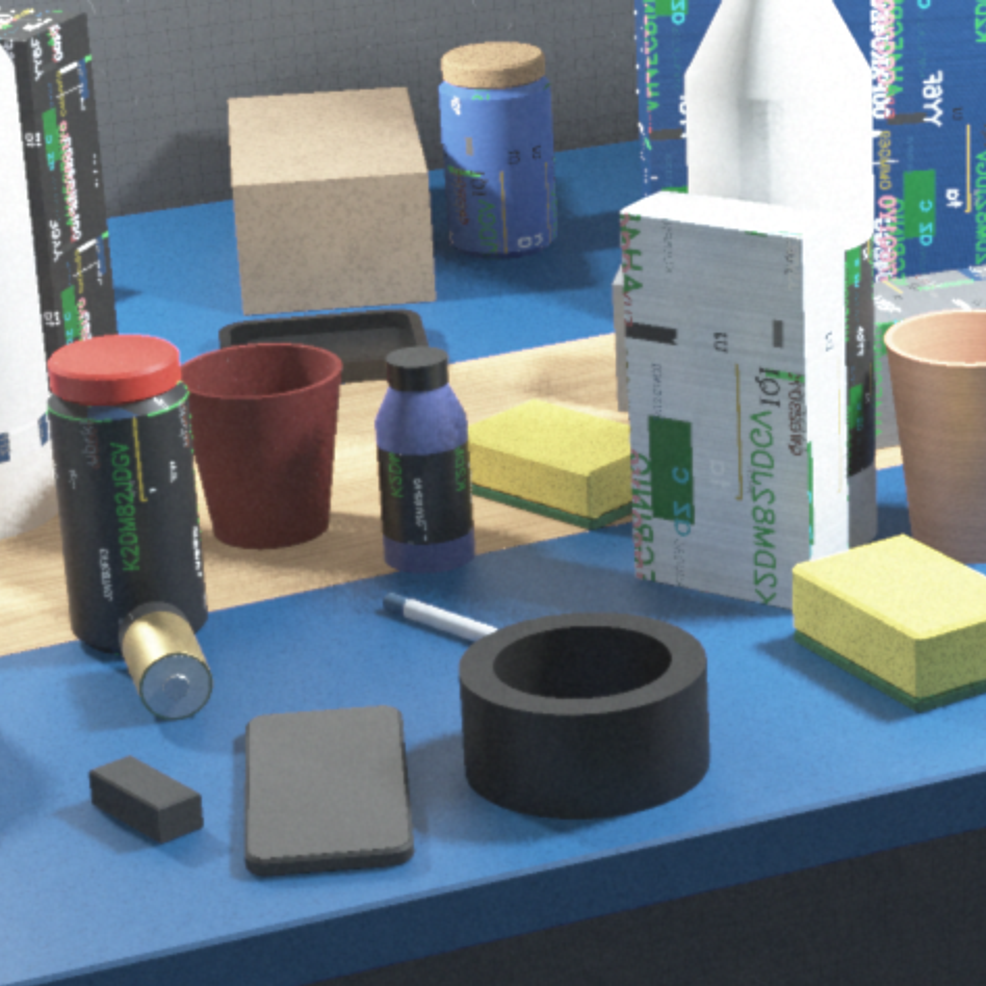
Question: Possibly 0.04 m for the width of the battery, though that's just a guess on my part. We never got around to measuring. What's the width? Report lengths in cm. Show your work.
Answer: Distance ≈ 152.0 cm
Edges: (132, 675), (199, 646)
Size in pixels = √((199 - 132)² + (675 - 646)²) = 73 px
Focal length ≈ 3430 px
True size = distance · size in pixels / focal length = 152.0 · 73 / 3430 = 3.2 cm
